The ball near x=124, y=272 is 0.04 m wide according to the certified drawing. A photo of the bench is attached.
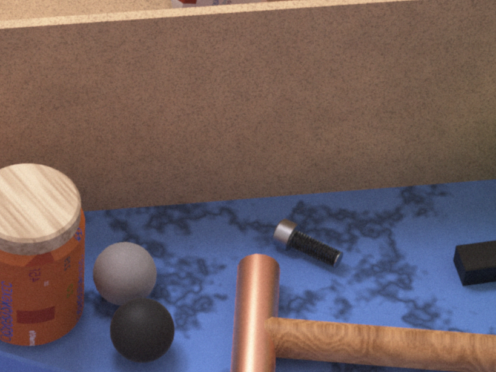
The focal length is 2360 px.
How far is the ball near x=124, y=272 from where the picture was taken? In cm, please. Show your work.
True size = 4.0 cm (your figure)
Endpoints: (94, 281), (154, 263)
Size in the image = sqrt((154 - 94)**2 + (281 - 263)**2) = 63 px
Distance = focal length * true size / size in the image = 2360 * 4.0 / 63 = 149.8 cm
